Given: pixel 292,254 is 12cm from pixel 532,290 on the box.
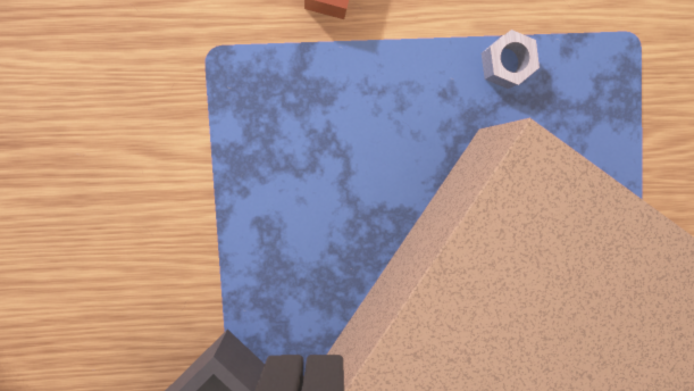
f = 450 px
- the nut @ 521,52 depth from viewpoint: 24cm
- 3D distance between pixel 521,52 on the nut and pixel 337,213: 13cm
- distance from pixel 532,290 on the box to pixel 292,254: 12cm
